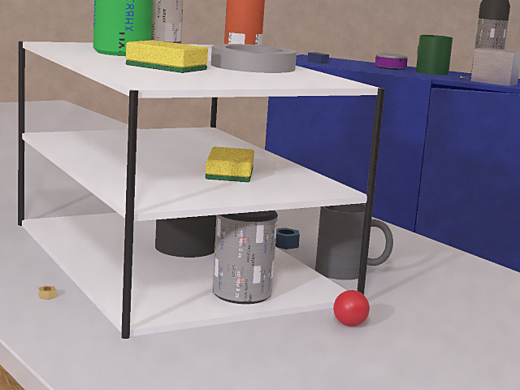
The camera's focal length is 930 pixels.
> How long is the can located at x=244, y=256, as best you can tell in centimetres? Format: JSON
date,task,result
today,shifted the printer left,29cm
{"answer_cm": 11}
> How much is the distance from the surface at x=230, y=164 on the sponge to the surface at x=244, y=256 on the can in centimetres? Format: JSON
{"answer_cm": 12}
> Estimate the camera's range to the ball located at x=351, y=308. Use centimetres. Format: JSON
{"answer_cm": 108}
